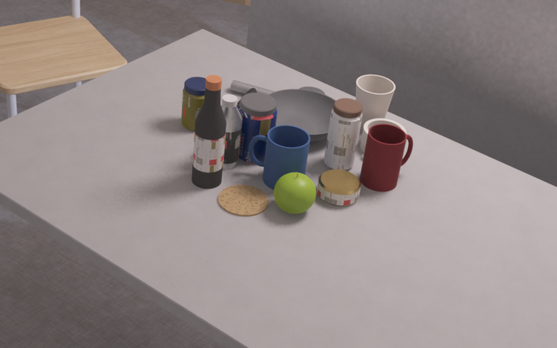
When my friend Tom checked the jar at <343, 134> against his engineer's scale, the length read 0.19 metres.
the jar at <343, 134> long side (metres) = 0.19
